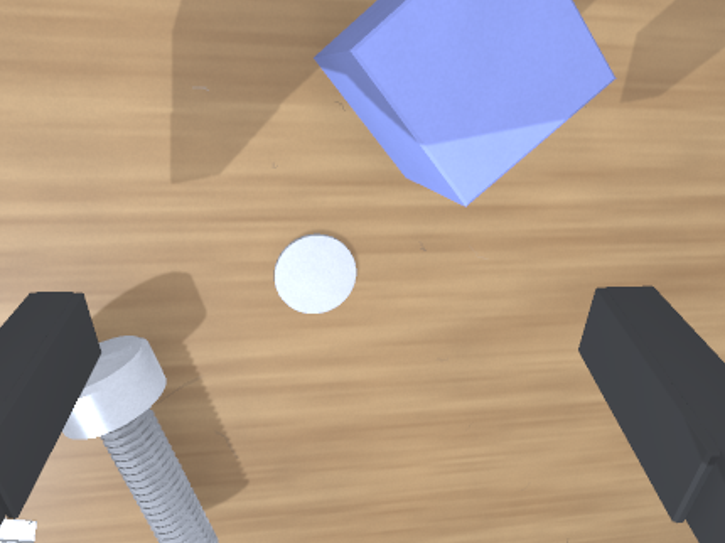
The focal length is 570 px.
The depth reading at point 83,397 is 0.138 m.
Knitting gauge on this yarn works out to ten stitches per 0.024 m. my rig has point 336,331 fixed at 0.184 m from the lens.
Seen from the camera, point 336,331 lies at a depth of 0.184 m.
